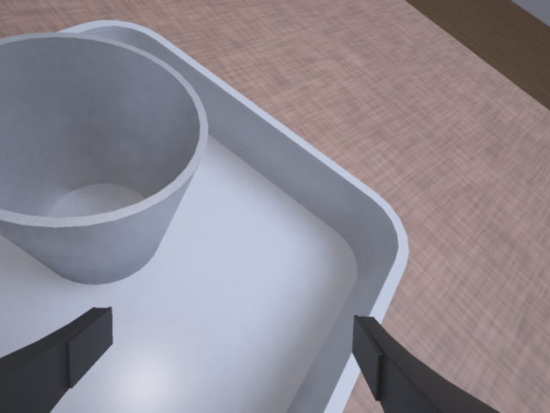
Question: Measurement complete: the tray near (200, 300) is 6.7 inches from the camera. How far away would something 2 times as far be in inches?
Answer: 13.4 inches.

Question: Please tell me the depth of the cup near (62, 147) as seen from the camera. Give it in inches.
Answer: 6.1 inches.

